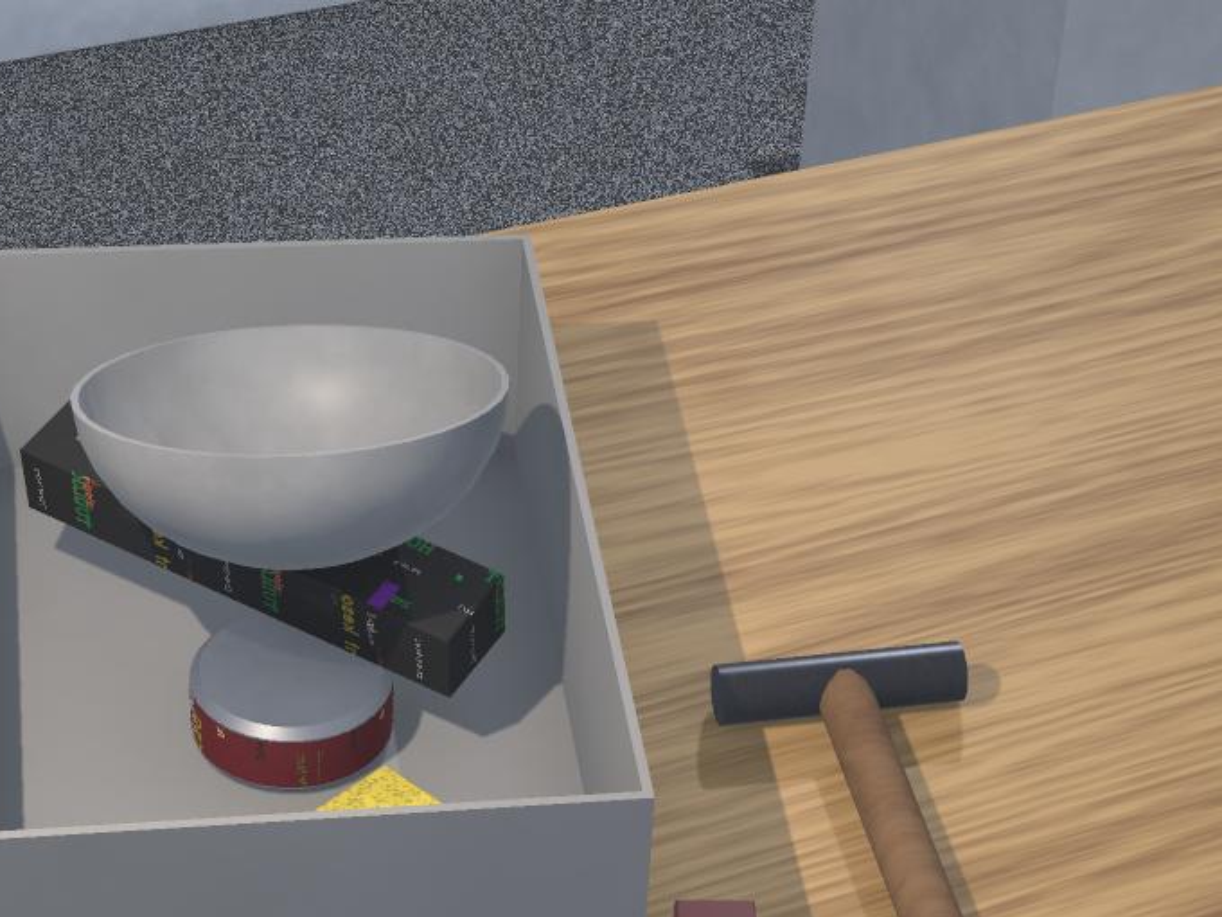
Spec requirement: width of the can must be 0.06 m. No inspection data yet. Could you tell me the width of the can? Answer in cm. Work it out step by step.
Depth: about 147.3 cm
Endpoints: (190, 669), (378, 754)
Size in the image = sqrt((378 - 190)^2 + (754 - 669)^2) = 206 px
Focal length: about 3520 px
True size = depth * size in the image / focal length = 147.3 * 206 / 3520 = 8.6 cm
